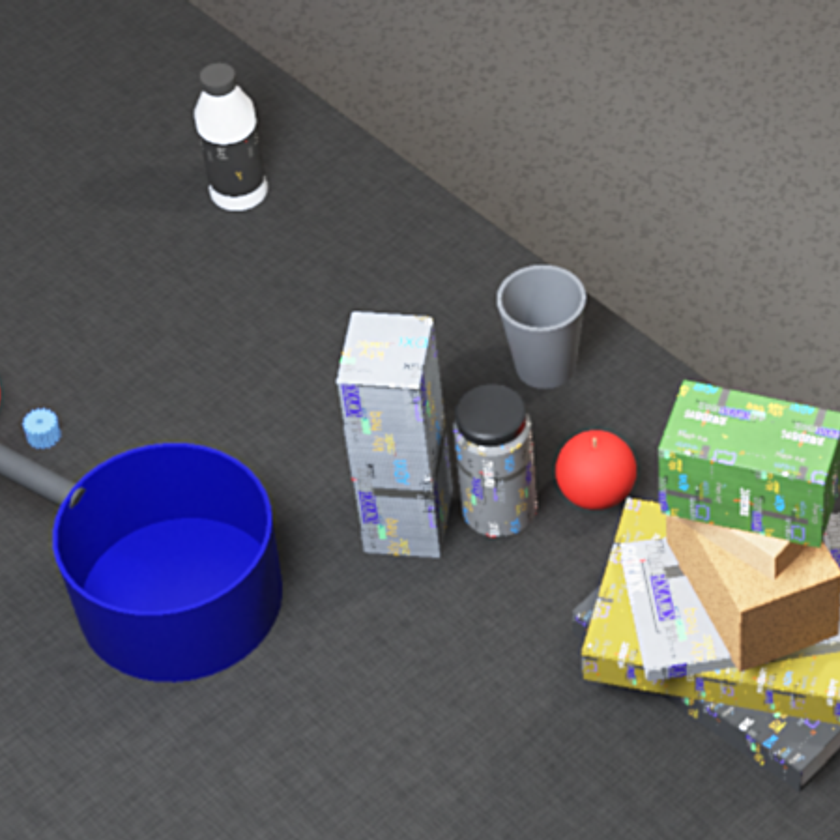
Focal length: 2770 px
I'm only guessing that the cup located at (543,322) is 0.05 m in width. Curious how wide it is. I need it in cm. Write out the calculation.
Distance ≈ 231.9 cm
Edges: (504, 327), (580, 327)
Span in pixels = 580 - 504 = 76 px
Real span = distance * span in pixels / focal length = 231.9 * 76 / 2770 = 6.4 cm
